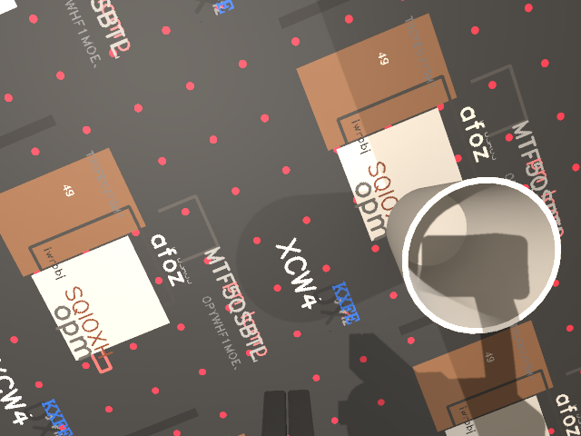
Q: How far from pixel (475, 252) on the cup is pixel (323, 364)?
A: 5.1 in
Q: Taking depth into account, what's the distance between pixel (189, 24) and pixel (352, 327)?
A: 8.9 in
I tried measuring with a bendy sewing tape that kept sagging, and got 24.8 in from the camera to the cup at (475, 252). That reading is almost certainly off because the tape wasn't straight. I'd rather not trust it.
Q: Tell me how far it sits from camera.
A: 11.1 in
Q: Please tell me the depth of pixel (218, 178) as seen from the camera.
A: 11.4 in
